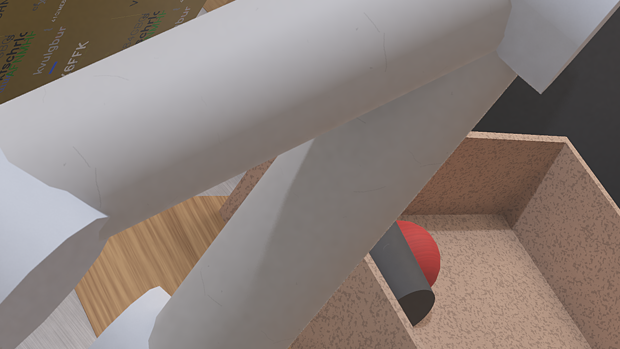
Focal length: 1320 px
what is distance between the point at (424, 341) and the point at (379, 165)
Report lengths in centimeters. 56.2 centimetres
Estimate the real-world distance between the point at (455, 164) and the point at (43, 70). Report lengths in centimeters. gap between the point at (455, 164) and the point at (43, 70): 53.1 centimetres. 53.1 centimetres
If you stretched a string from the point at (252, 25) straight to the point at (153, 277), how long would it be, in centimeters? 55.7 centimetres
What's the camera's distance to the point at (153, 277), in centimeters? 113.9 centimetres
